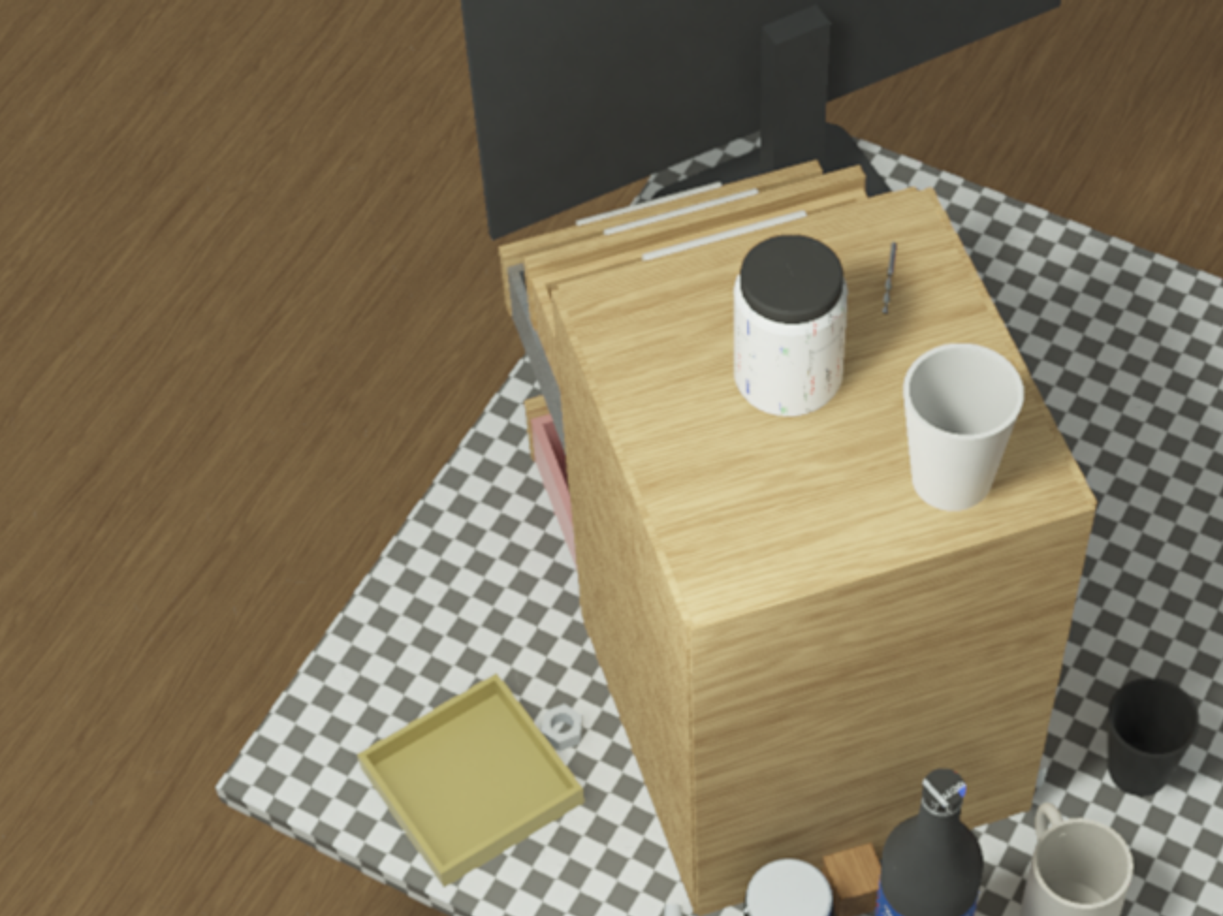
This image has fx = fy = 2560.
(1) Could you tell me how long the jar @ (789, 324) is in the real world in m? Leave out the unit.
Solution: 0.13
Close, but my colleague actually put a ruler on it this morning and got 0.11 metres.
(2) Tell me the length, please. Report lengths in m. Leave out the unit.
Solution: 0.11
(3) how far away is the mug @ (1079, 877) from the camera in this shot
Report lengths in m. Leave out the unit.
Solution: 1.77
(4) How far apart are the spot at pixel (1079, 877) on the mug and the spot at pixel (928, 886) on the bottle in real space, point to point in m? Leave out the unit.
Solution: 0.21
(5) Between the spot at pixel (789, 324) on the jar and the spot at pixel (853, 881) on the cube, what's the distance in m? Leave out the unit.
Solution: 0.46
